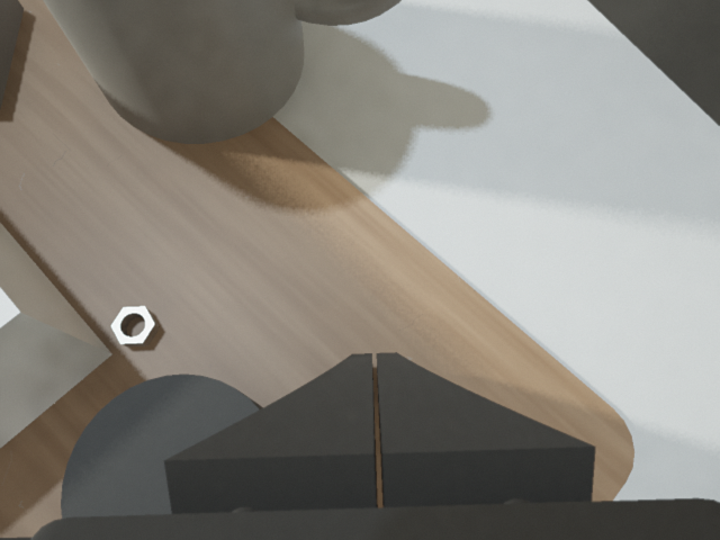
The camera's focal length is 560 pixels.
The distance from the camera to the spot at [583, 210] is 169 mm.
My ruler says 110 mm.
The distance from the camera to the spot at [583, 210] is 110 mm.
